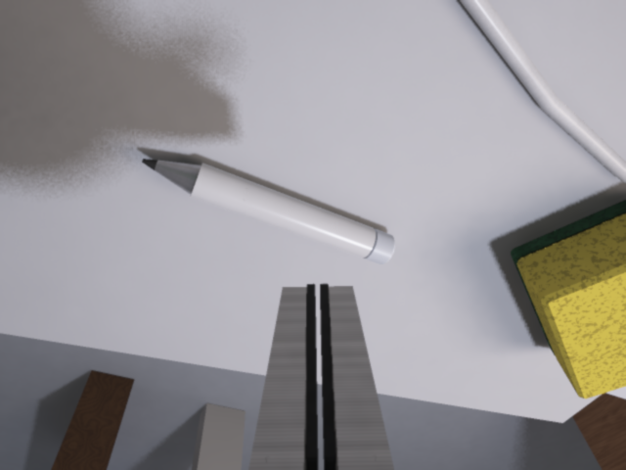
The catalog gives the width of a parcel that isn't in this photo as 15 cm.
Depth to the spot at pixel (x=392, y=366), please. The distance between the lens and the spot at pixel (x=392, y=366) is 24 cm.
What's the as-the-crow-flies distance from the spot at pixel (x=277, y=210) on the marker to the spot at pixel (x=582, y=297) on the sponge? The spot at pixel (x=277, y=210) on the marker and the spot at pixel (x=582, y=297) on the sponge are 12 cm apart.
